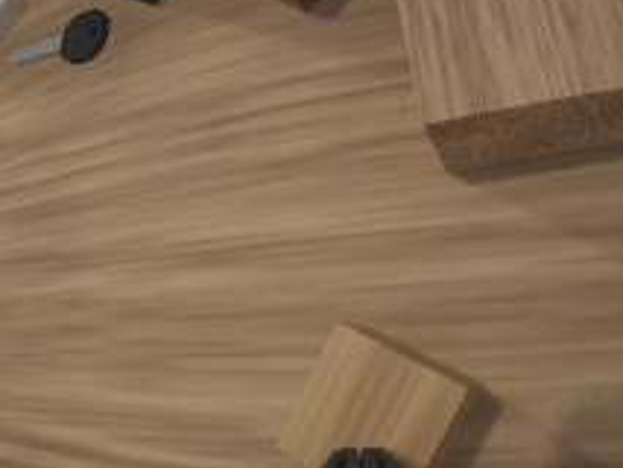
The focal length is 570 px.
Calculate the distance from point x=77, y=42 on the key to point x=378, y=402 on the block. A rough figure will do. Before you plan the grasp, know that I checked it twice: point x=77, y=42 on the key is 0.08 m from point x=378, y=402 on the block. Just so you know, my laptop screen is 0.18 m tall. 0.08 m
